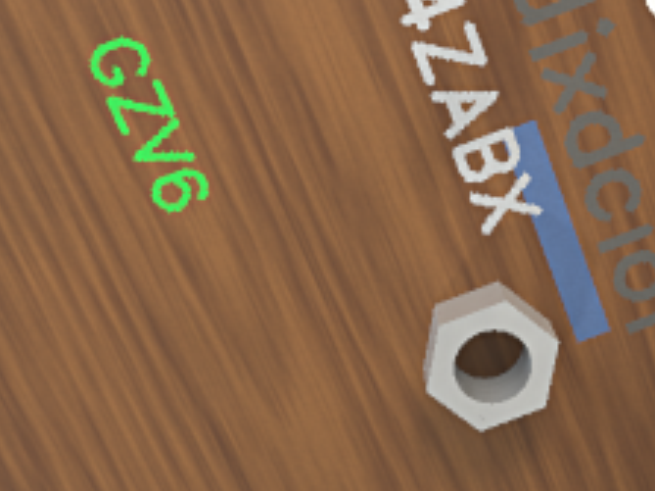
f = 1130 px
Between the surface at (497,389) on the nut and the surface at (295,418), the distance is 3.4 cm.
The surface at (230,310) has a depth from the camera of 18.6 cm.
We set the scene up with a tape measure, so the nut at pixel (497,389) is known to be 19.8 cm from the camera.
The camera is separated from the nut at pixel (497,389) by 19.8 cm.
